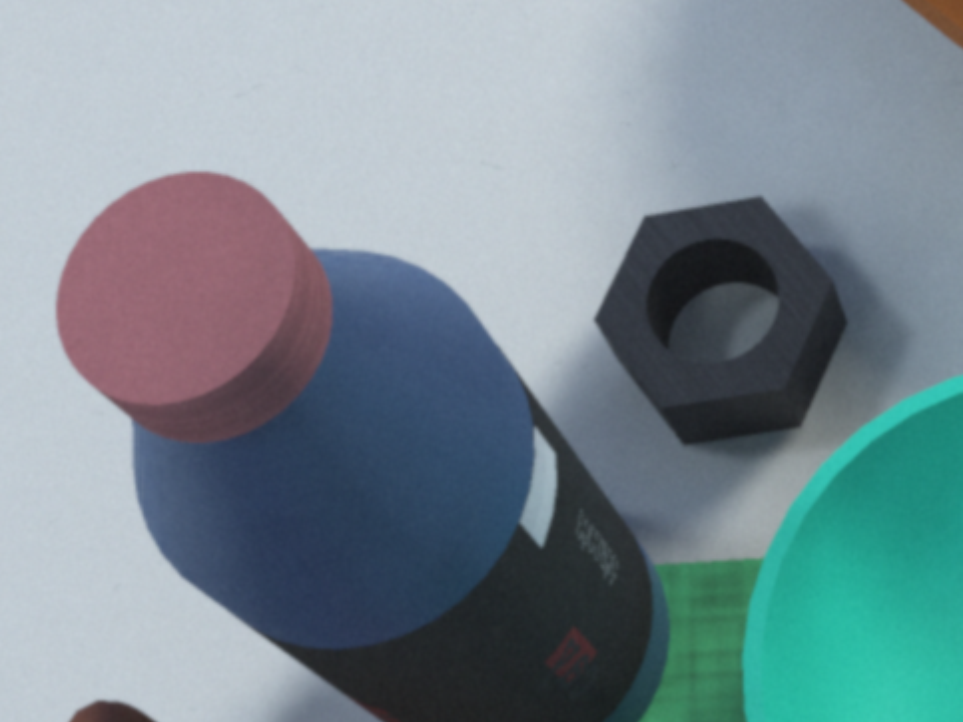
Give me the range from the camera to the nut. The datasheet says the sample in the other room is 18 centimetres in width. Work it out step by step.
Physical span ≈ 3.9 cm
Edge pixels: (638, 386), (810, 253)
Span in pixels = √((810 − 638)² + (386 − 253)²) = 217 px
Focal length ≈ 2210 px
Distance = focal length × physical span ÷ span in pixels = 2210 × 3.9 ÷ 217 = 39.7 cm
